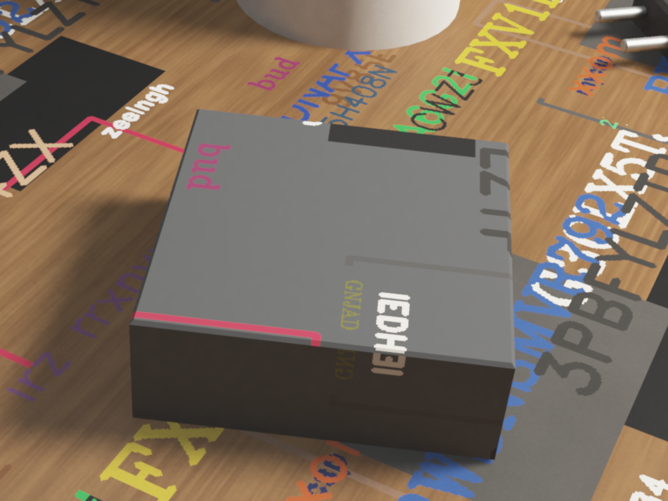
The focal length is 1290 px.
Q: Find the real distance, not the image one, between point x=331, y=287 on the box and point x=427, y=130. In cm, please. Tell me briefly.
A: Estimated: 11.3 centimetres.
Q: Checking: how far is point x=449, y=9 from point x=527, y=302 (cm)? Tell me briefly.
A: About 13.5 centimetres, straight-line.
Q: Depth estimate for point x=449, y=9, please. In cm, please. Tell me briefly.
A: Depth: 41.6 centimetres.
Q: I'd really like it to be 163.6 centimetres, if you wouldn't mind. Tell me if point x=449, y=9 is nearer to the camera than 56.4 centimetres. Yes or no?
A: yes
